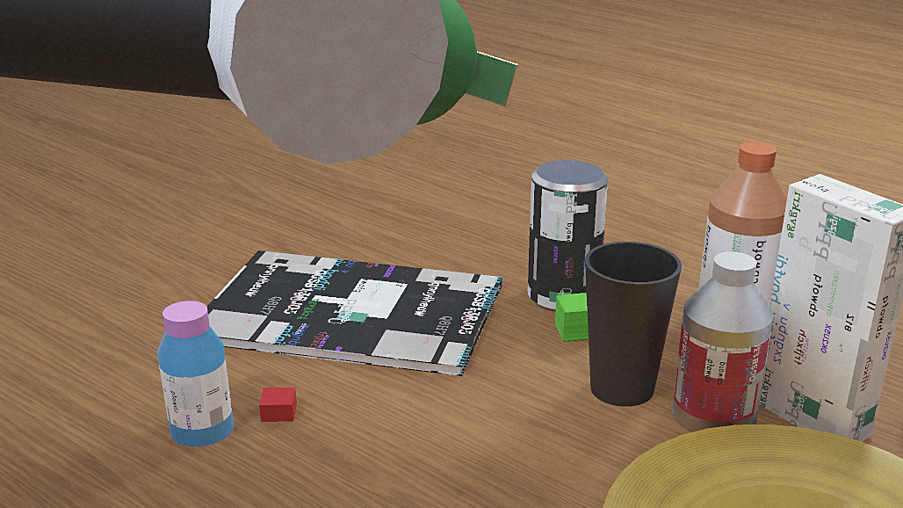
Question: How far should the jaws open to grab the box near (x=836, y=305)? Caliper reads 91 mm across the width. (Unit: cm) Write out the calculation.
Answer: True size = 9.1 cm (from the question)
So the width is 9.1 cm.
